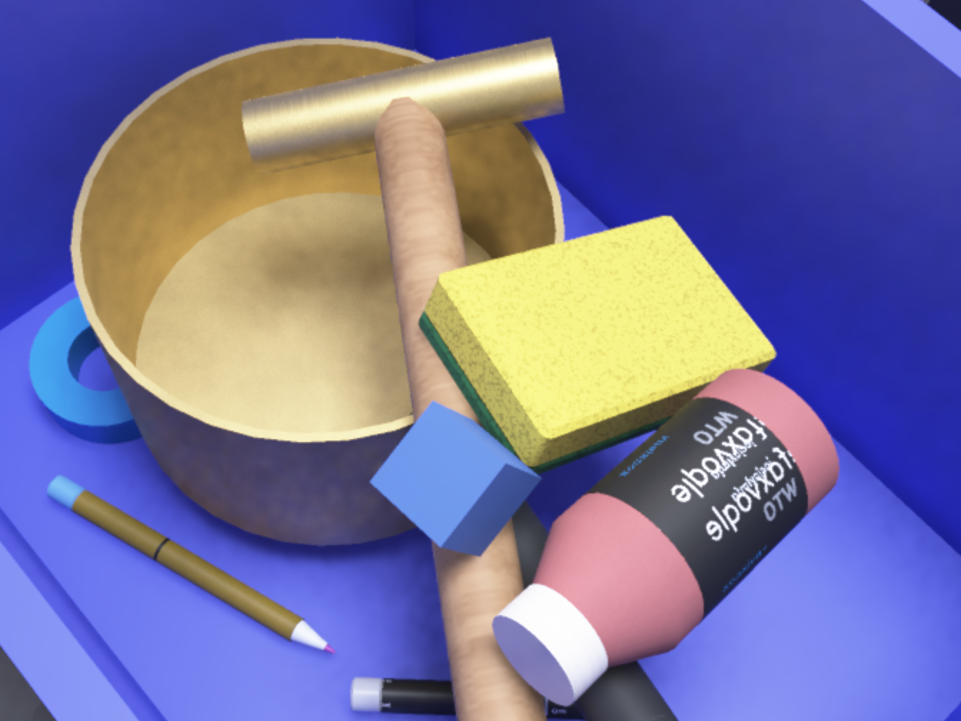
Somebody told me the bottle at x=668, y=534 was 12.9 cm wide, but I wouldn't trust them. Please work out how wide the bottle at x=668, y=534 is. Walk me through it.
Depth: about 36.7 cm
Endpoints: (602, 478), (722, 599)
Span in pixels = sqrt((722 - 602)^2 + (599 - 478)^2) = 170 px
Focal length: about 1350 px
True span = depth * span in pixels / focal length = 36.7 * 170 / 1350 = 4.6 cm
